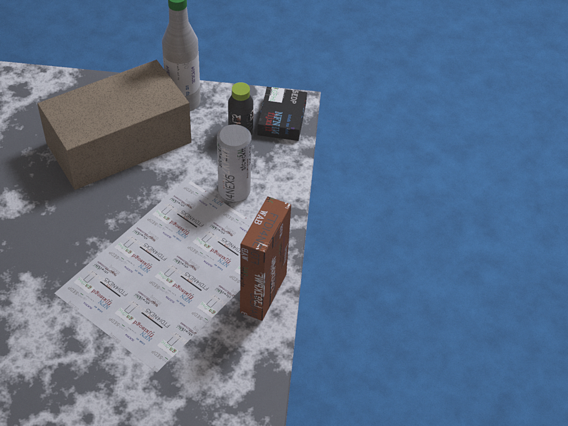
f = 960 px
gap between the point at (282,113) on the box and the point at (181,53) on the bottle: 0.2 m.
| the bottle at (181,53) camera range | 1.56 m. |
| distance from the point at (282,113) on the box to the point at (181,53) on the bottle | 0.2 m. |
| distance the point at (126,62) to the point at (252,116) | 1.47 m. |
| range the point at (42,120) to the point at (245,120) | 0.33 m. |
